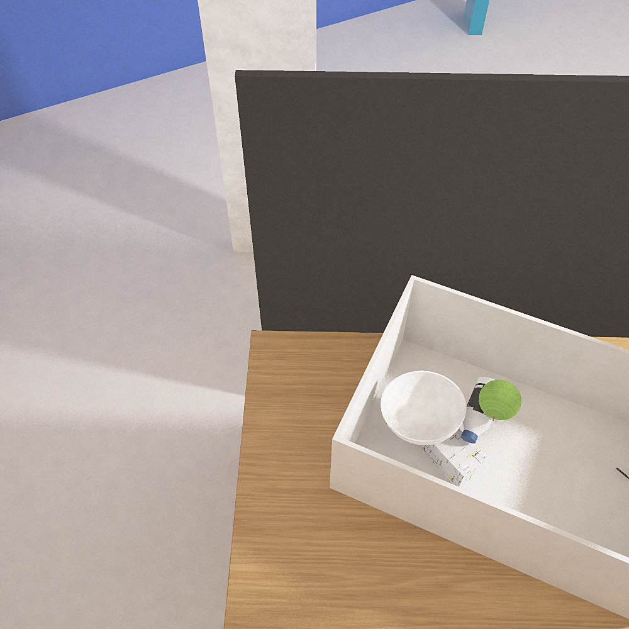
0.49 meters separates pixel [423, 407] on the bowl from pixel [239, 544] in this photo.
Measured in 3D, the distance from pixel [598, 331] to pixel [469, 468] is 0.94 meters.
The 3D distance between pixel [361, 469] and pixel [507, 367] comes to 0.49 meters.
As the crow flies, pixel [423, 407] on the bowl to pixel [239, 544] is 0.49 meters.
